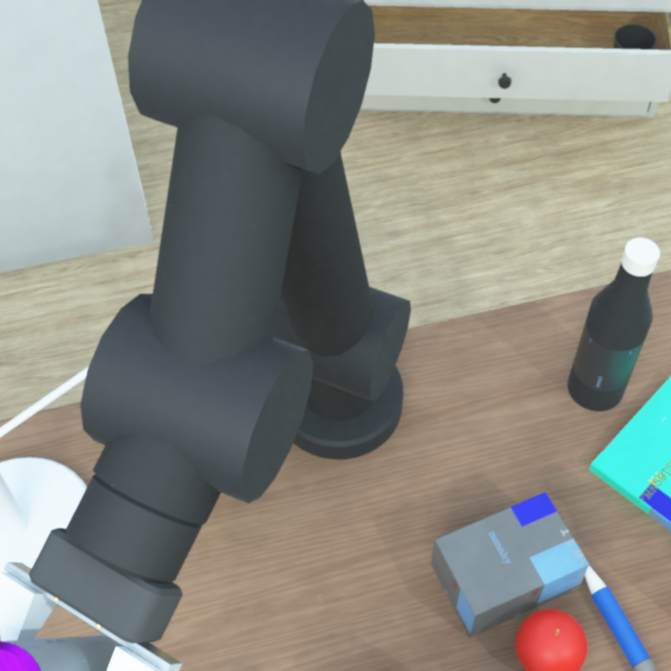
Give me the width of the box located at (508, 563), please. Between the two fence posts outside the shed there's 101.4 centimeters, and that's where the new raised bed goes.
12.7 centimeters.
